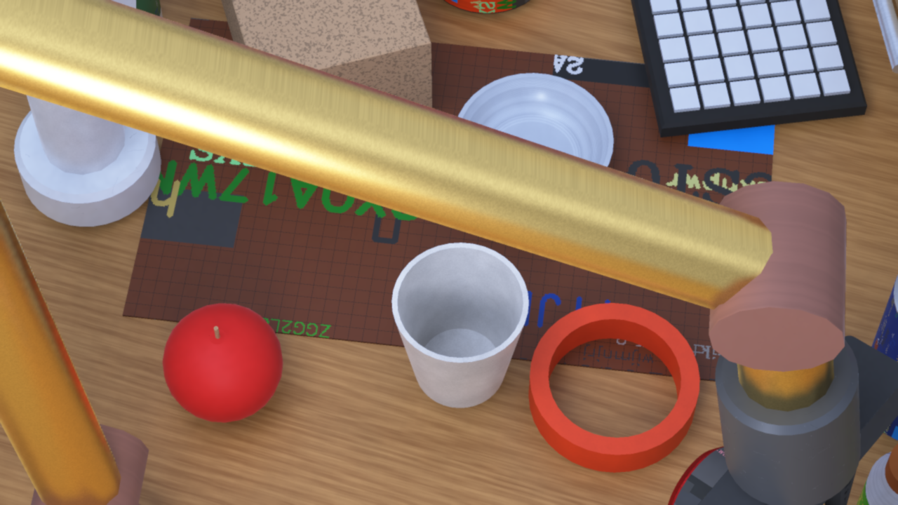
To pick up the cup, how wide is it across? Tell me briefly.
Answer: Something like 0.07 metres.
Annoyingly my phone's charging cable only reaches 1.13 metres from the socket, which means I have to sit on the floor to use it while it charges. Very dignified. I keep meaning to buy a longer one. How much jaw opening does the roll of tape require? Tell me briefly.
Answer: 0.1 metres or so.
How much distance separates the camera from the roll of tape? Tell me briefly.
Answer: Looks like 1.25 metres.
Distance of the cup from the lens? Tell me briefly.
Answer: The depth is 1.26 metres.
